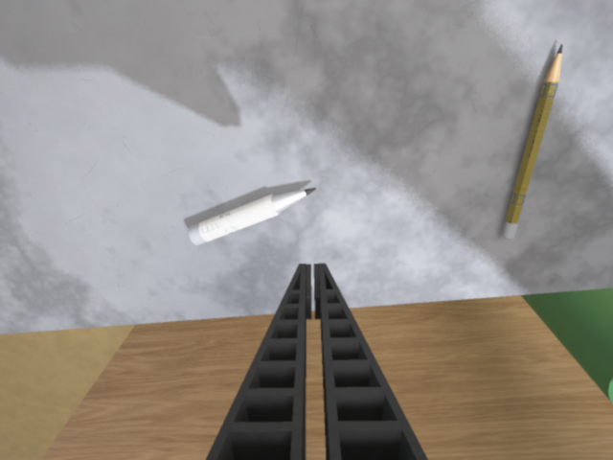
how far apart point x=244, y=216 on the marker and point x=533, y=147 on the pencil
184 millimeters.
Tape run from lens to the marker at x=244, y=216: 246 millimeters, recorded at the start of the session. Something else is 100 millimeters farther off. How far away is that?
346 millimeters.
